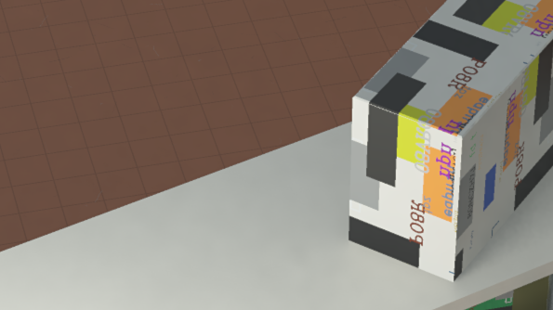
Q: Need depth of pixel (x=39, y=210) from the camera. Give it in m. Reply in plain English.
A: Pixel (x=39, y=210) sits about 3.04 meters away.
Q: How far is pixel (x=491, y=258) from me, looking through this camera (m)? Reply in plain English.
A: I'd say 1.52 meters.
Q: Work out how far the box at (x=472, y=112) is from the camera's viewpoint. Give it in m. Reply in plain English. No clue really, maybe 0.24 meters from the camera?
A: Looks like 1.46 meters.
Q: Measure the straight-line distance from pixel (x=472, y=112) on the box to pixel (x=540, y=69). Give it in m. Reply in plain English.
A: Estimated: 0.07 meters.
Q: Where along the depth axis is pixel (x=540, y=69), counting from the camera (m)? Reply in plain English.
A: 1.51 meters from the camera.
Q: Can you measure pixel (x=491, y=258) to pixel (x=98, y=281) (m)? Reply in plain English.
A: I get 0.21 meters.
